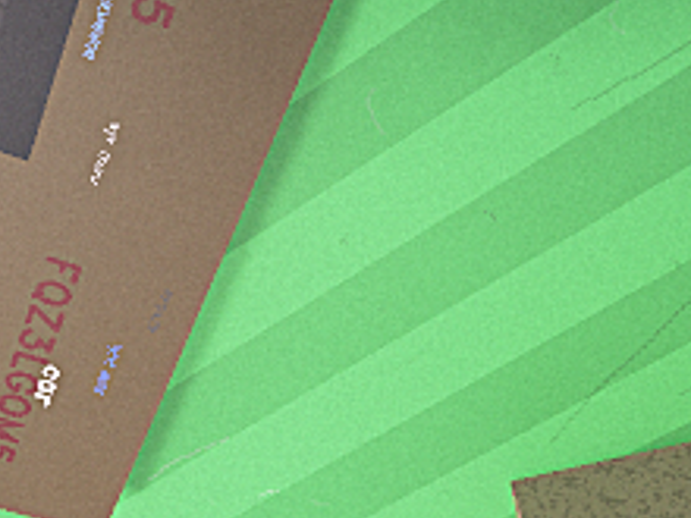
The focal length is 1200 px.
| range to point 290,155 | 21.3 centimeters |
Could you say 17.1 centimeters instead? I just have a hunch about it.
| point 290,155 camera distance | 21.3 centimeters |
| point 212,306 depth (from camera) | 22.7 centimeters |
